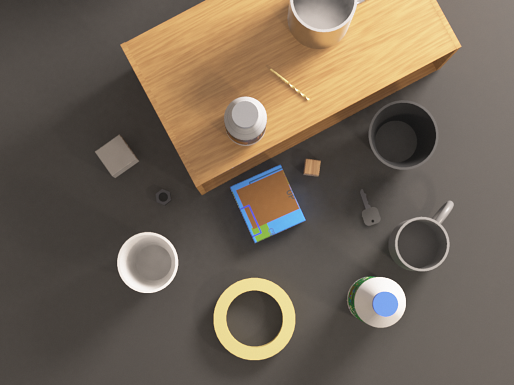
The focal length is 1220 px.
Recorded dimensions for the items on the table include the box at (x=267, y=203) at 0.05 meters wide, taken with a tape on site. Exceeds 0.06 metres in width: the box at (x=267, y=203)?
No.

